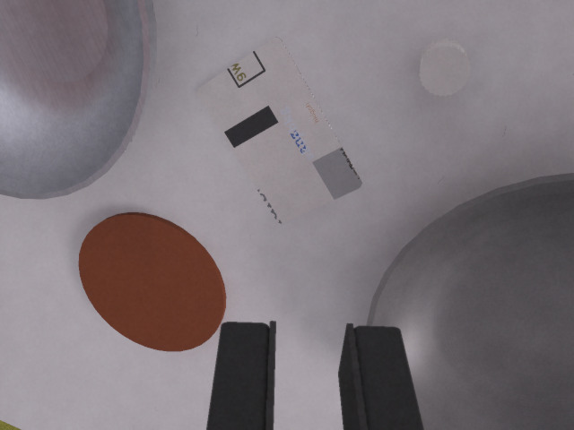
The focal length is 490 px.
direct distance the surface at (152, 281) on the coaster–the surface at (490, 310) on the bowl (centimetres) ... 20.2
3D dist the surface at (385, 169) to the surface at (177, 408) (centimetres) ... 24.5
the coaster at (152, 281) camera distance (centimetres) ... 31.4
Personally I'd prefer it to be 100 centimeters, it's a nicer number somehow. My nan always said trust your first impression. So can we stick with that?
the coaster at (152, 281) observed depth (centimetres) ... 31.4
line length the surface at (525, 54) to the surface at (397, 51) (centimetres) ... 5.4
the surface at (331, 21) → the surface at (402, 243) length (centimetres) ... 11.8
